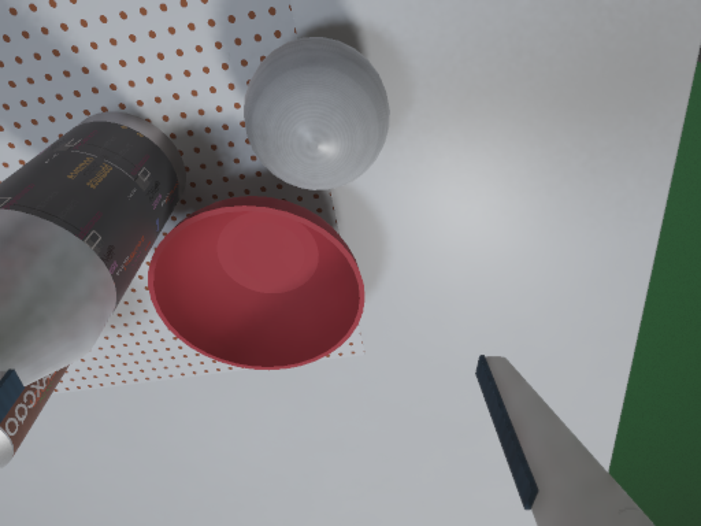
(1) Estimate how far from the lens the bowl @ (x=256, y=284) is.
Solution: ~30.7 cm
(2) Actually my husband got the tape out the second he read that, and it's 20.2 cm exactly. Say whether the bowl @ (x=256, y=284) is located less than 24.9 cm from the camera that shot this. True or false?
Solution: true
